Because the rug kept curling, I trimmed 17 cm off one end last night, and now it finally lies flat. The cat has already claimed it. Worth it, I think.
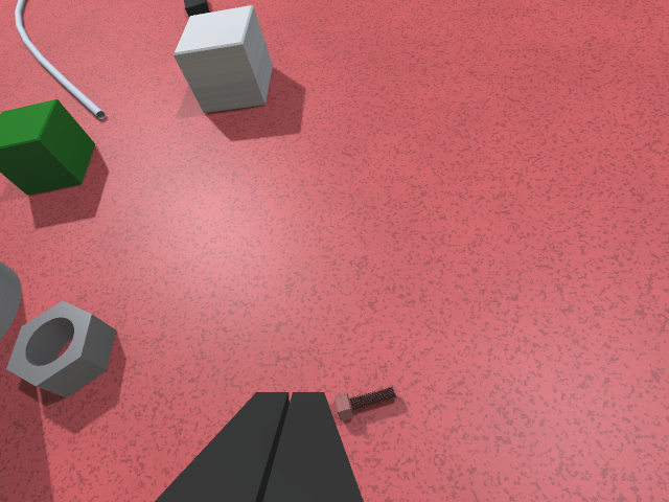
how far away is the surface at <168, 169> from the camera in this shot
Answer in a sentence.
The distance between the lens and the surface at <168, 169> is 24.3 cm.

